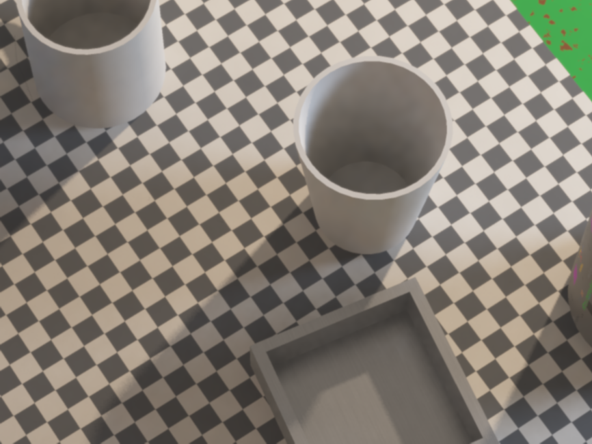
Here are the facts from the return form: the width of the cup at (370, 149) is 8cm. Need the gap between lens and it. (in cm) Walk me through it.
Real span: about 8.0 cm, as given
Edges: (294, 117), (432, 183)
Span in pixels = sqrt((432 - 294)^2 + (183 - 117)^2) = 153 px
Focal length: about 2140 px
Distance from the camera = focal length * real span / span in pixels = 2140 * 8.0 / 153 = 111.9 cm
